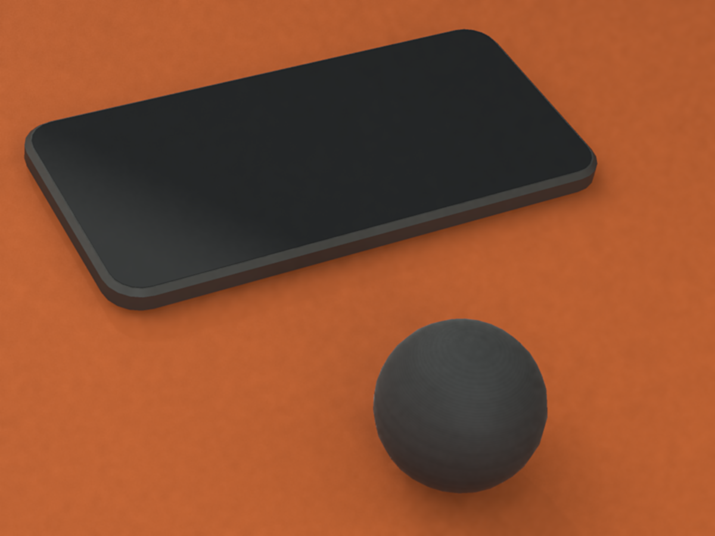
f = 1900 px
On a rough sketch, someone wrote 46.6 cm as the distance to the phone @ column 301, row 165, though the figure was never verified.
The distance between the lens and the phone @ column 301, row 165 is 54.7 cm.
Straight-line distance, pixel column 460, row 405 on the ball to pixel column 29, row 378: 11.5 cm.
